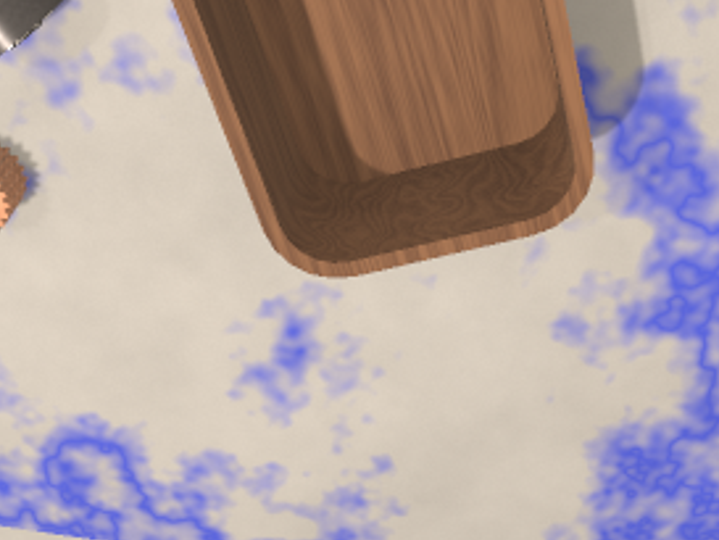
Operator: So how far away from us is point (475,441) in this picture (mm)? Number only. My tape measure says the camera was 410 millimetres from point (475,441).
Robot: 410
